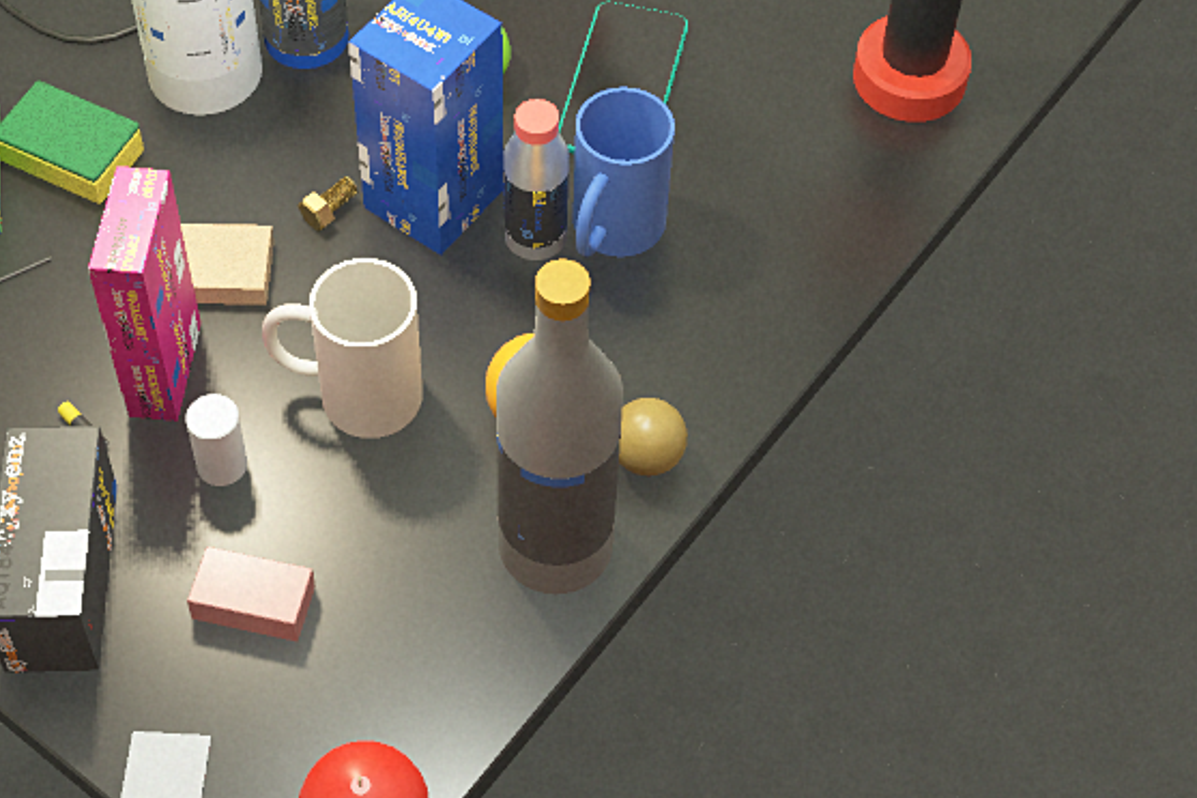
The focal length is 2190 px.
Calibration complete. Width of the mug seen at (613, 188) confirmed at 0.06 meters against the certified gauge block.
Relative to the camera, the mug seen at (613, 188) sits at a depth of 1.39 meters.
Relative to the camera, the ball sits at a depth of 1.31 meters.
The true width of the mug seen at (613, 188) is 0.06 meters.
